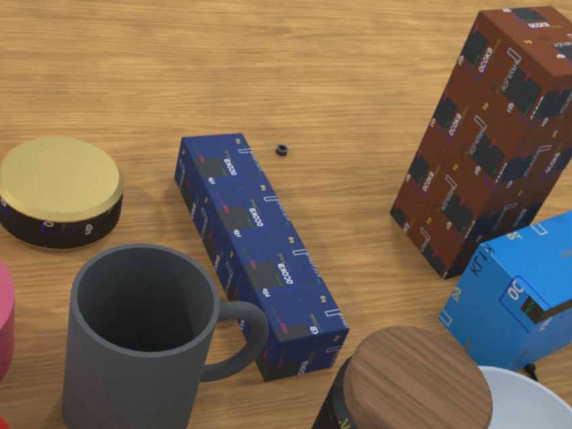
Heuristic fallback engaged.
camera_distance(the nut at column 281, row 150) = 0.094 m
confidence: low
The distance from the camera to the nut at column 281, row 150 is 0.66 m.
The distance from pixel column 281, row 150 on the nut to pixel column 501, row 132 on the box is 0.203 m.
